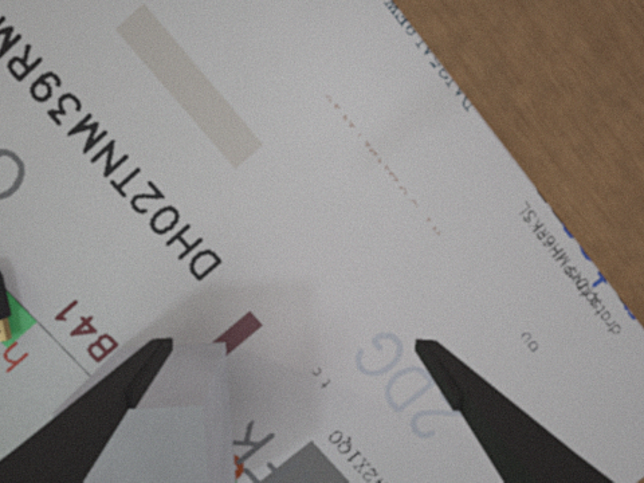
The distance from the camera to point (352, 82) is 22.5 centimetres.
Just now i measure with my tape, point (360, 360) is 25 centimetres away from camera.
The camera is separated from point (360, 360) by 25 centimetres.
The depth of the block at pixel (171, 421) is 17.1 centimetres.
